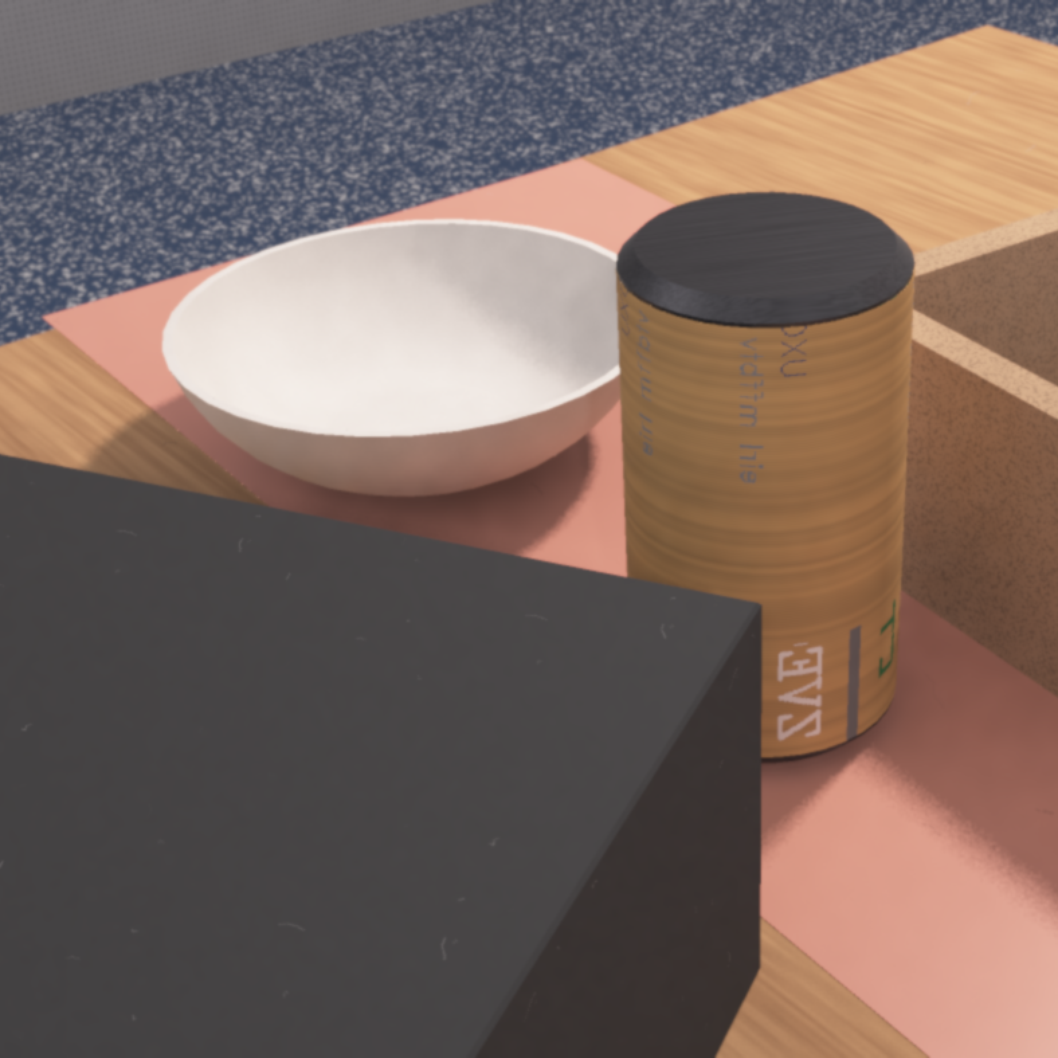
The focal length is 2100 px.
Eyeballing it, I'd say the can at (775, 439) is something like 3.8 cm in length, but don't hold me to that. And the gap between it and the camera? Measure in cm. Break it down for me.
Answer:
Real size ≈ 13.3 cm
Endpoints: (765, 192), (765, 761)
Size in pixels = 761 - 192 = 569 px
Depth = focal length × real size / size in pixels = 2100 × 13.3 / 569 = 49.1 cm
